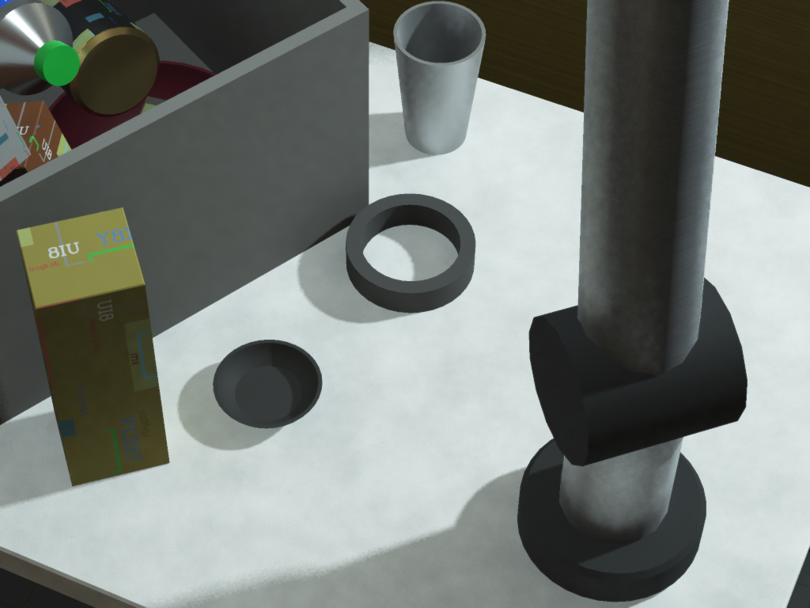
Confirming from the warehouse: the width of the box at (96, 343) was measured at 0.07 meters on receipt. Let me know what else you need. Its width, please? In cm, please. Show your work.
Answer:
Actual size = 7.0 cm (as stated)
No estimate is needed, so the answer is 7.0 cm.
